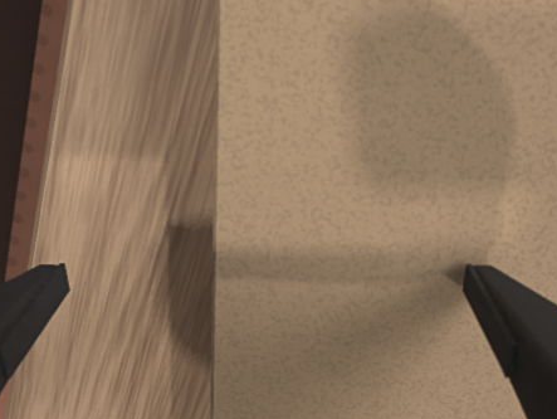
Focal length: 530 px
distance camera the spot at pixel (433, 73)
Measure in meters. 0.08 m.
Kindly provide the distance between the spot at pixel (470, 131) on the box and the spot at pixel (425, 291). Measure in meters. 0.03 m.
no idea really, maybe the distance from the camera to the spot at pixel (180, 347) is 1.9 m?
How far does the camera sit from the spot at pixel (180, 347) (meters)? 0.16 m.
